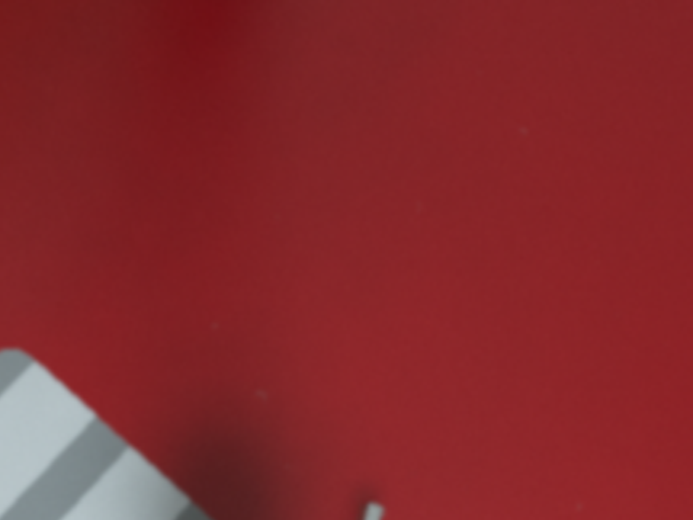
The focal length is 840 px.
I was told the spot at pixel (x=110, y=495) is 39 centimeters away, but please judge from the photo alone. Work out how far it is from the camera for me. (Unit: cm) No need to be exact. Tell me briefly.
The depth of the spot at pixel (x=110, y=495) is 30 centimeters.
